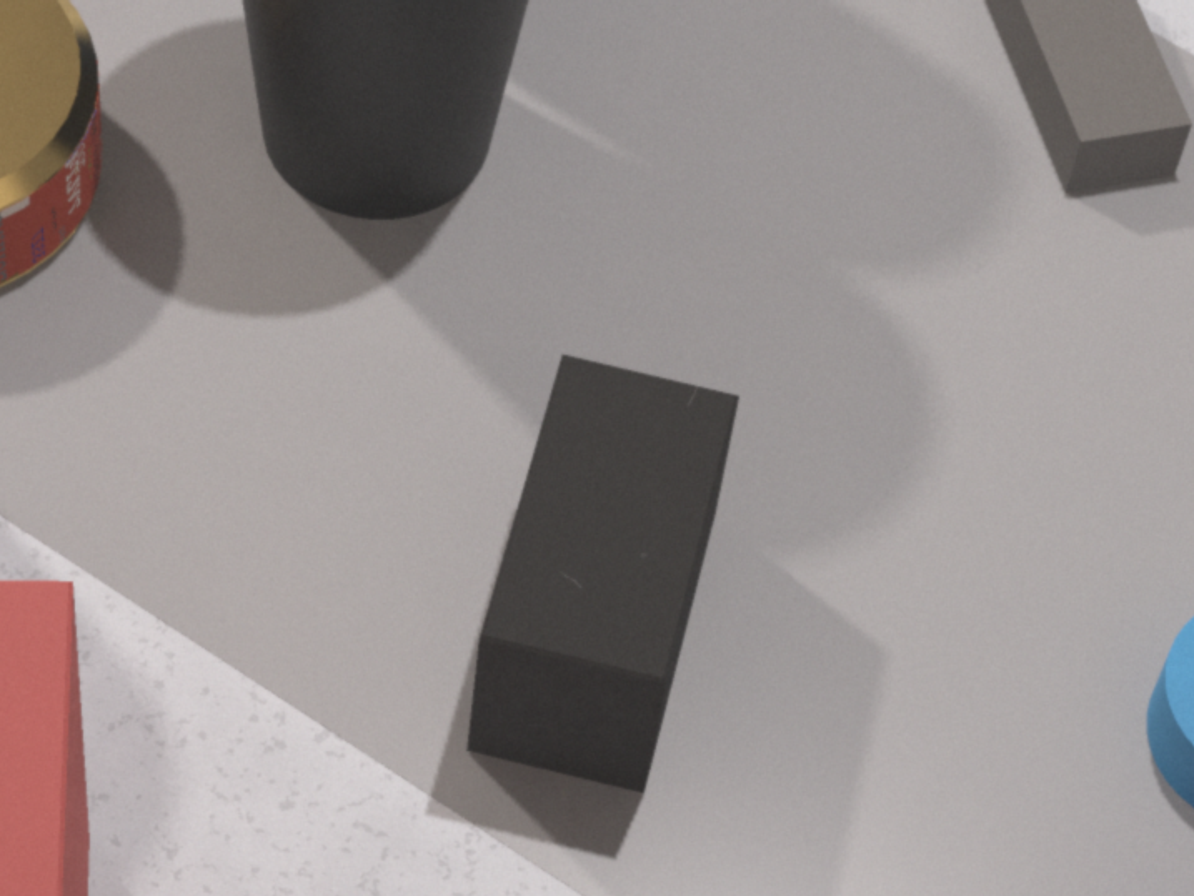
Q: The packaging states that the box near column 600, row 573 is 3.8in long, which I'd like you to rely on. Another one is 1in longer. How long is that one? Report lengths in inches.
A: 4.8in
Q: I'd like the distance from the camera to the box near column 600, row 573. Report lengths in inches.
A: 33.3in
